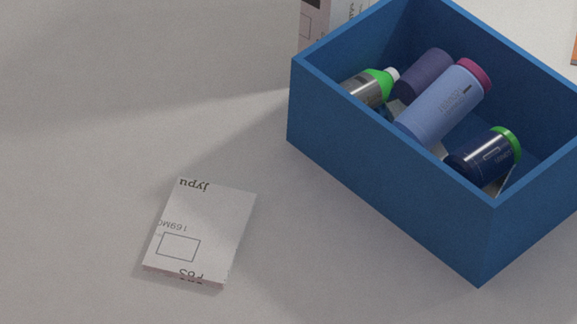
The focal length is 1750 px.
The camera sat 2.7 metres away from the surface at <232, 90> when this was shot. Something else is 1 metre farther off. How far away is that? 3.7 metres
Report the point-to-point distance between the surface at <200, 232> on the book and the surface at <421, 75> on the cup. about 0.41 metres
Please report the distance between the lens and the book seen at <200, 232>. about 2.49 metres
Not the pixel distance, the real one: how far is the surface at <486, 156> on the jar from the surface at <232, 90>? about 0.46 metres
